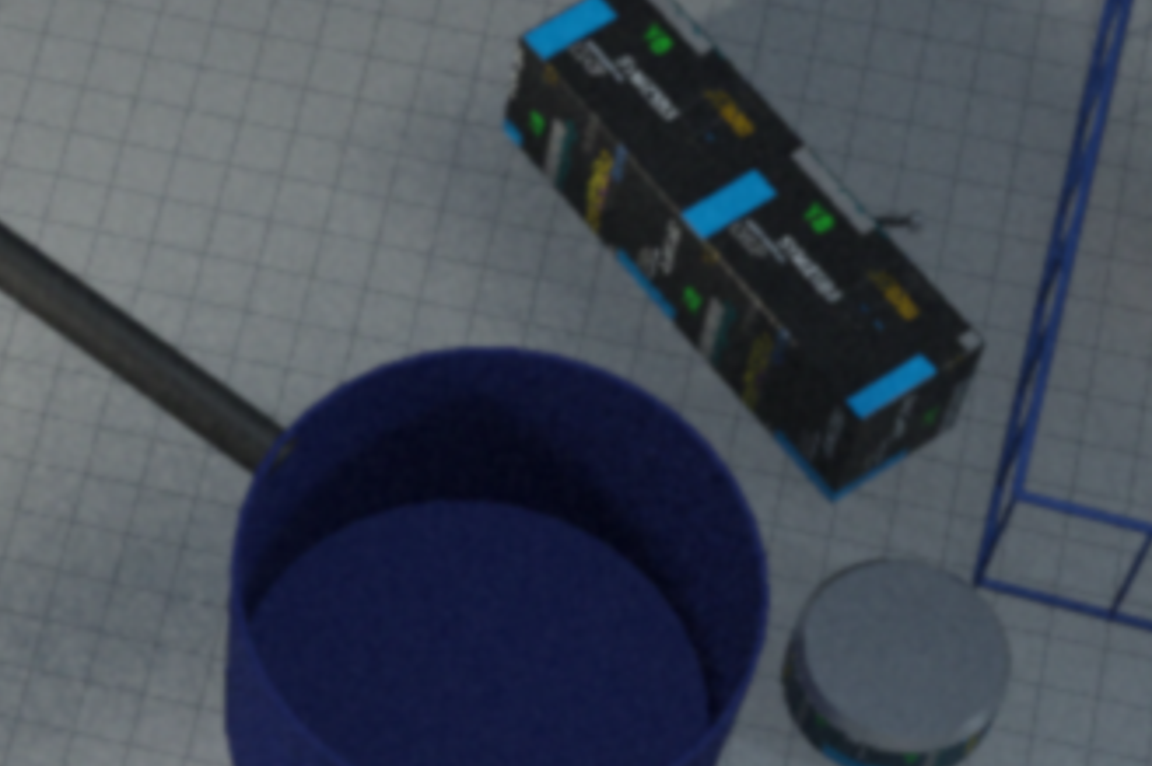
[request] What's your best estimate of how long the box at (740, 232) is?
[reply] That's around 0.23 m.
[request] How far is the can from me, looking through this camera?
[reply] Its depth is about 1.66 m.
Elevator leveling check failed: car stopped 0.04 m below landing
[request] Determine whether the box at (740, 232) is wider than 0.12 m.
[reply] nope
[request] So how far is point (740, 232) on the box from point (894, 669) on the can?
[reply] About 0.19 m.
